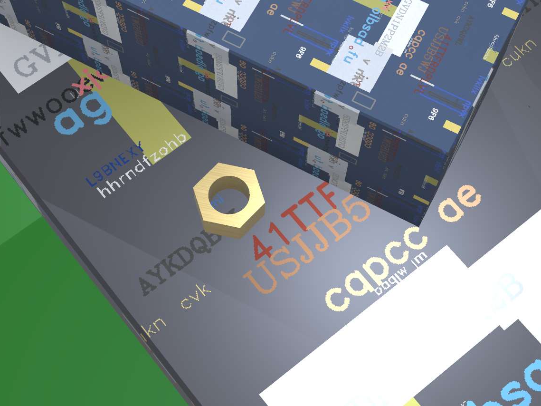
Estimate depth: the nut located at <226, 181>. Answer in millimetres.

423

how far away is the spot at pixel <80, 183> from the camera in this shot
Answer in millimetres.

430

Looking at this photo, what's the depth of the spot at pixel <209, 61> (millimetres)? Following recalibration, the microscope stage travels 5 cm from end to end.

388

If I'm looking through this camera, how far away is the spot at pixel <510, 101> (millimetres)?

448

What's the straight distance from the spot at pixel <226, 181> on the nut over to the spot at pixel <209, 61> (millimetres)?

57

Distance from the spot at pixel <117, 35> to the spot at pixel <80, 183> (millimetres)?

64

